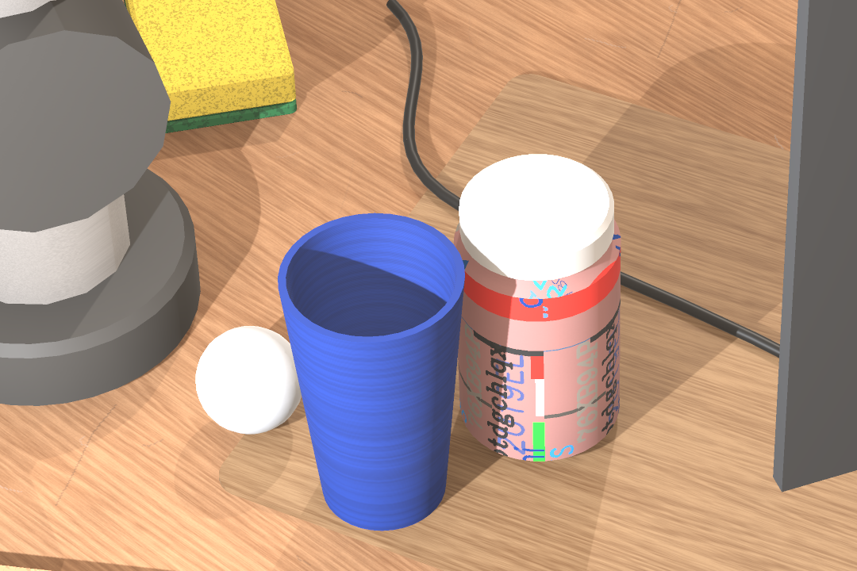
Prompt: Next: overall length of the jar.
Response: ~0.4 feet

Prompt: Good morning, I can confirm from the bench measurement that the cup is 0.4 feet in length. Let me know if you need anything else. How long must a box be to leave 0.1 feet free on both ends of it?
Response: 0.6 feet

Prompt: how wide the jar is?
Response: ~0.2 feet

